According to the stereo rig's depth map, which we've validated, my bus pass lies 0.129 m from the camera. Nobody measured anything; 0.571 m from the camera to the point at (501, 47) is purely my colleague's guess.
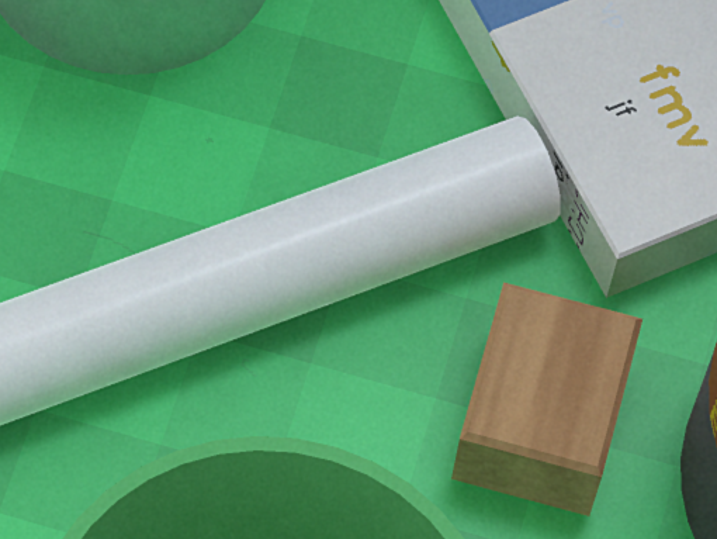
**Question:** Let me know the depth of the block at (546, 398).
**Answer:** 0.66 m

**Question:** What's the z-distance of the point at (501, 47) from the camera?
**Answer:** 0.704 m

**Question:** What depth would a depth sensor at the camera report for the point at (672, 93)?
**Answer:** 0.701 m

